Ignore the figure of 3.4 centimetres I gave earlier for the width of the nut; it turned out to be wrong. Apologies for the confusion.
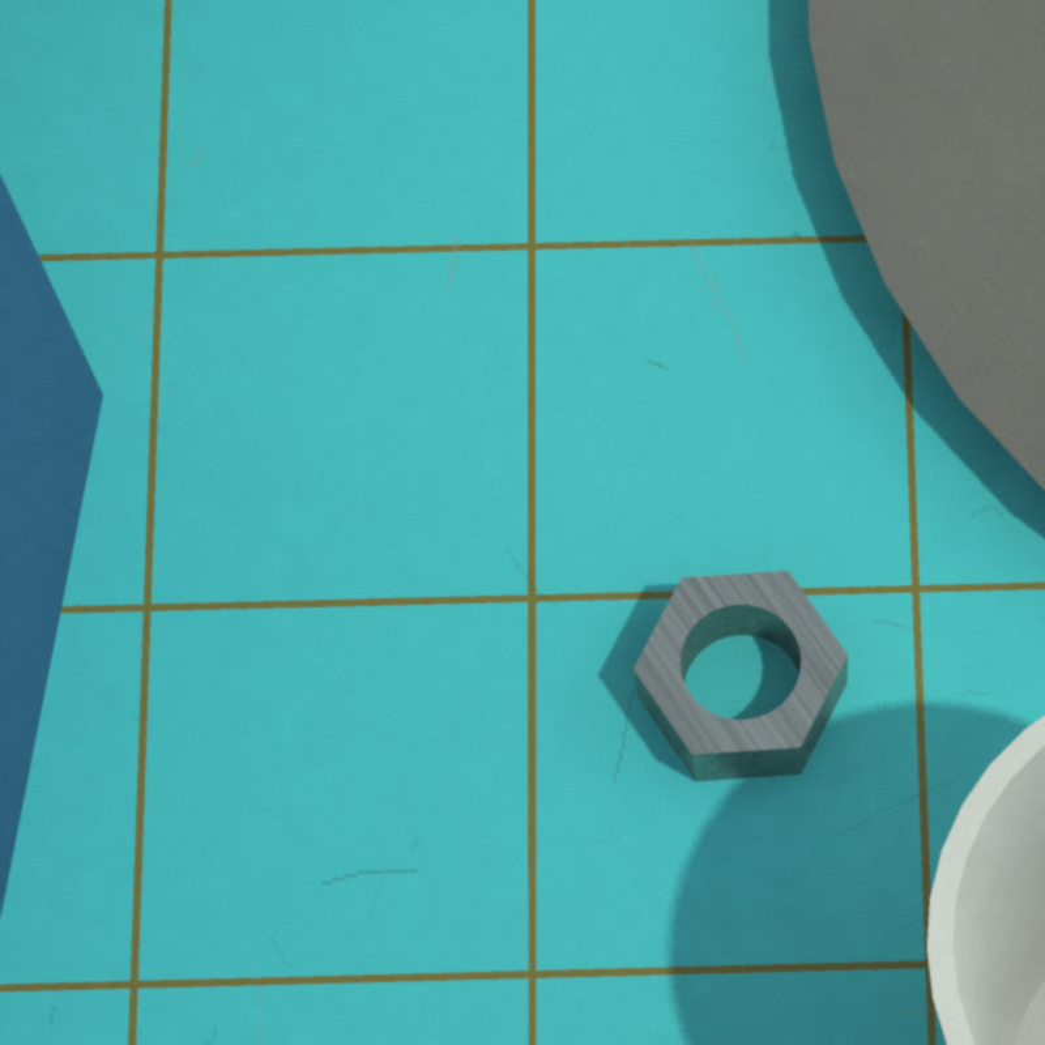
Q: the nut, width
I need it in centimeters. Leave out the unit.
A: 2.9
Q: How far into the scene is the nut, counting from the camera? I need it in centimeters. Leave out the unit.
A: 54.6
